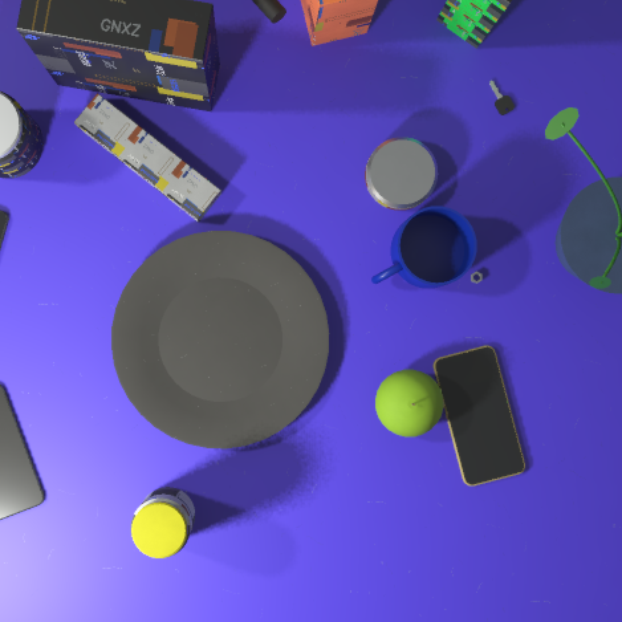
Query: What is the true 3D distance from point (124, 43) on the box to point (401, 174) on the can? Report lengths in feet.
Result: 1.4 feet
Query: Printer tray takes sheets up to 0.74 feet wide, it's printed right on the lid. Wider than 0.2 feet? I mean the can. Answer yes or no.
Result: Yes
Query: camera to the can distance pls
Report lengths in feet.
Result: 5.4 feet
